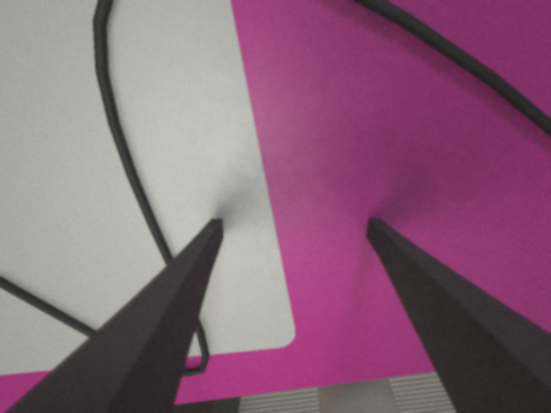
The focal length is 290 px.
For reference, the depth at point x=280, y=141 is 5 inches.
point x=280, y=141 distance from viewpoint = 5 inches.
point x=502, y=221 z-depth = 5.4 inches.
